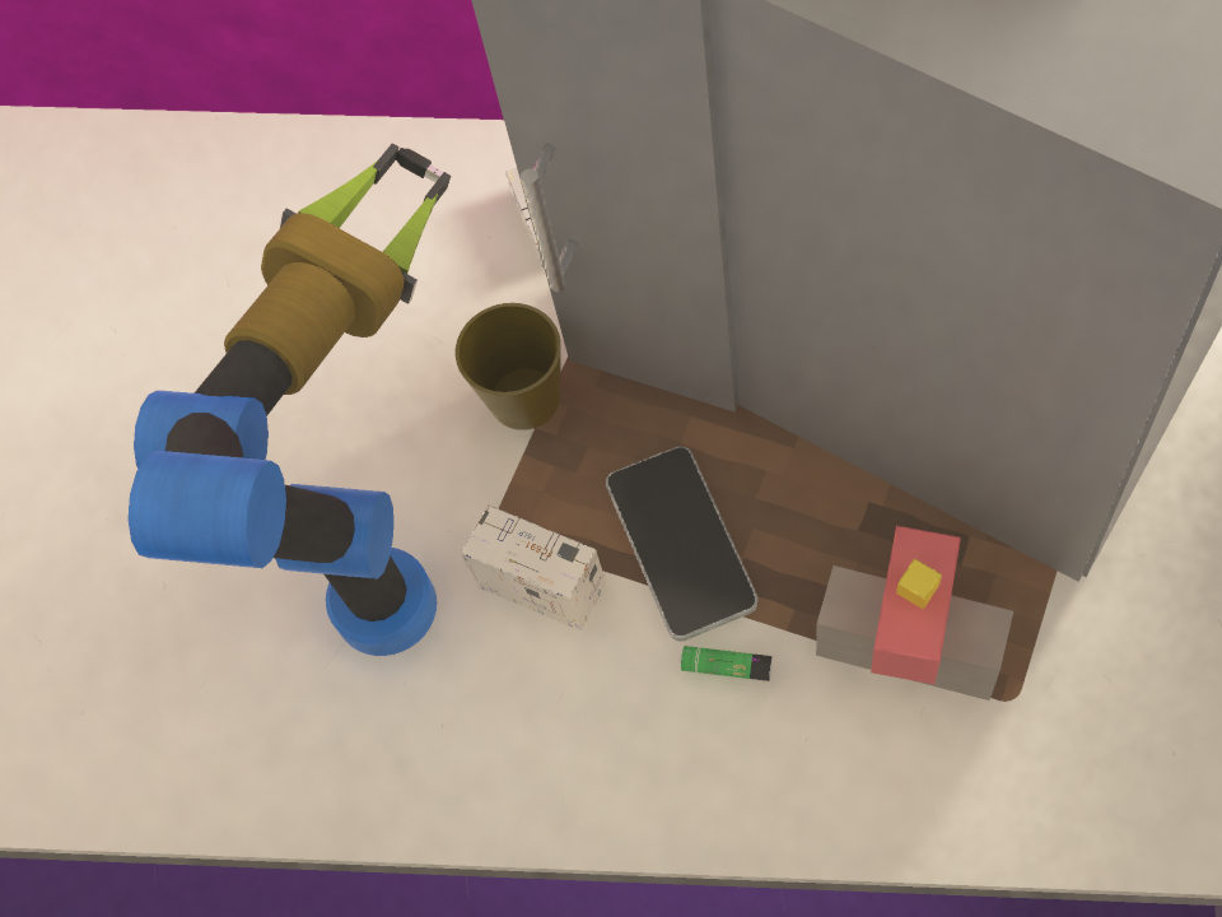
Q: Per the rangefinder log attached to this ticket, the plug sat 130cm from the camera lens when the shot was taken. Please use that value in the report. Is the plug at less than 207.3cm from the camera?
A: yes
